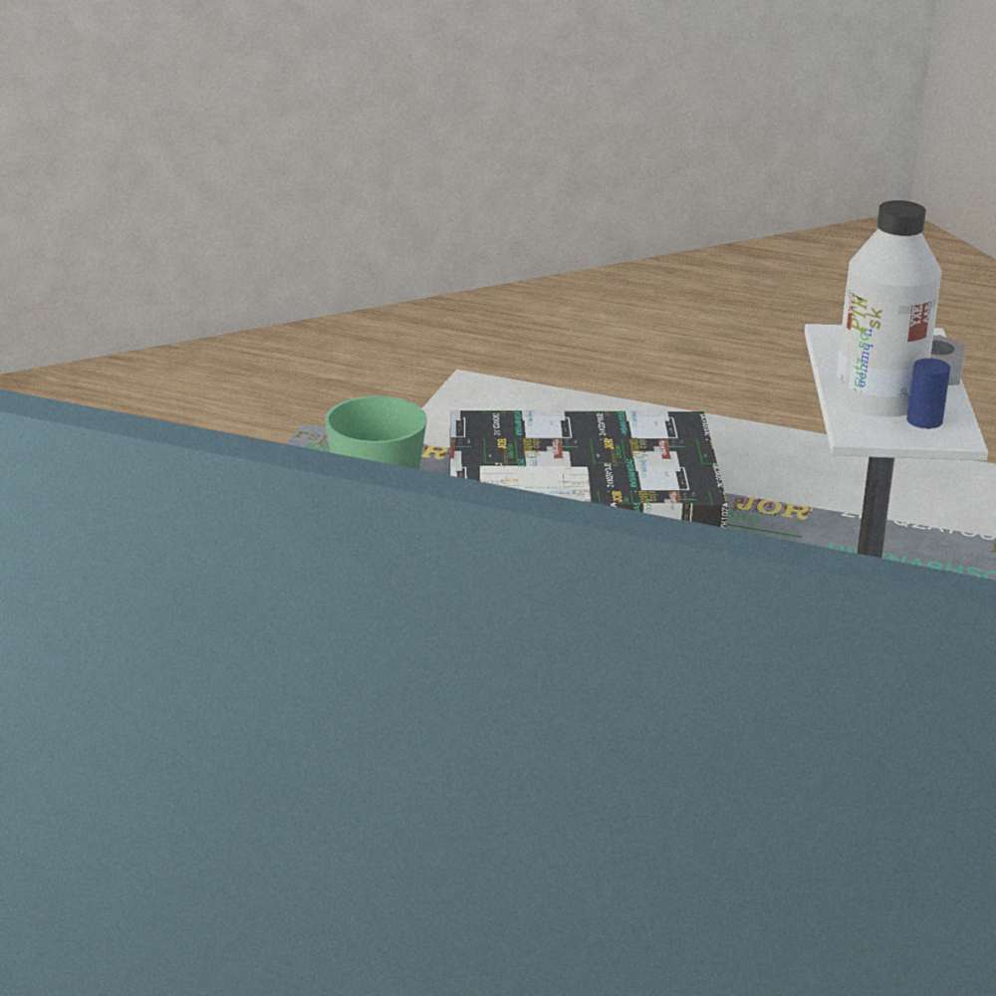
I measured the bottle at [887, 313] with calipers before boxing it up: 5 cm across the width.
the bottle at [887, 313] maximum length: 12 cm
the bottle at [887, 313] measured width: 5 cm
